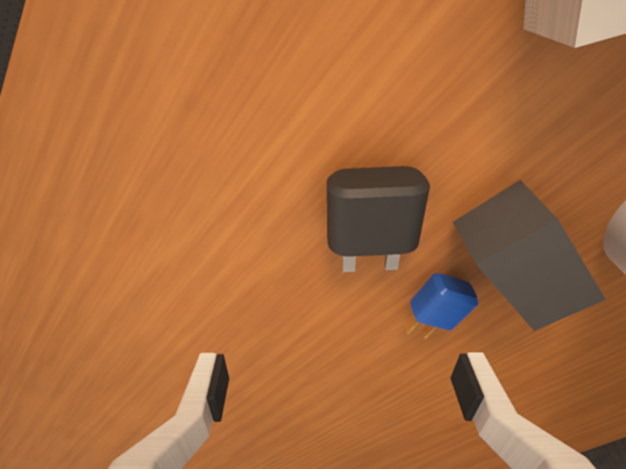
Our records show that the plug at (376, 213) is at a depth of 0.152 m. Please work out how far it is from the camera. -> 0.152 m
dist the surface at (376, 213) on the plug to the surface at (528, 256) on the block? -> 0.071 m
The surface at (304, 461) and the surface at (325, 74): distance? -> 0.38 m
